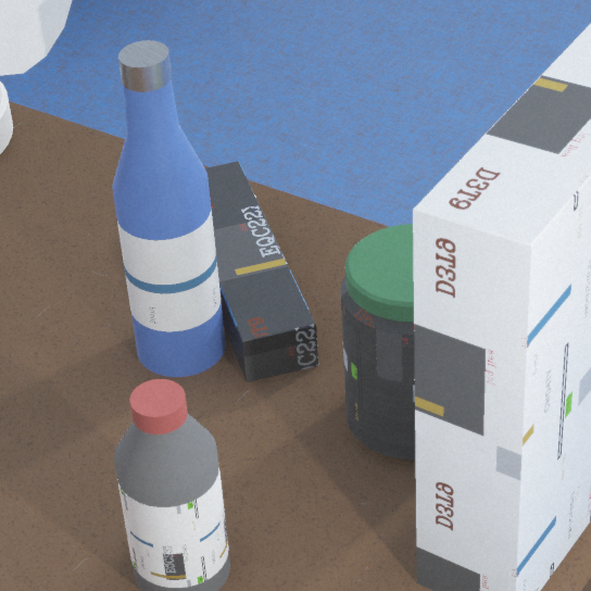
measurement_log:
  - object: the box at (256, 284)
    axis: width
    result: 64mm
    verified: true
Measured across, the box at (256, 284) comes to 64mm.
